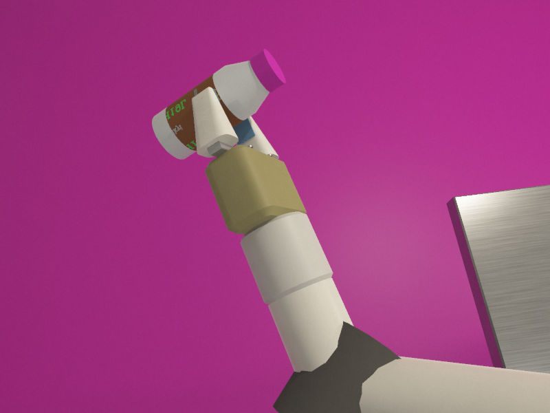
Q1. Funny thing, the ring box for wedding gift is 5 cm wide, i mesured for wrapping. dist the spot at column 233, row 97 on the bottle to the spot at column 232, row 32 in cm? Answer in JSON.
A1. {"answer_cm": 138.5}

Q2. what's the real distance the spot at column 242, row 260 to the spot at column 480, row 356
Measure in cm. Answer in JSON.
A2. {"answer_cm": 70.9}

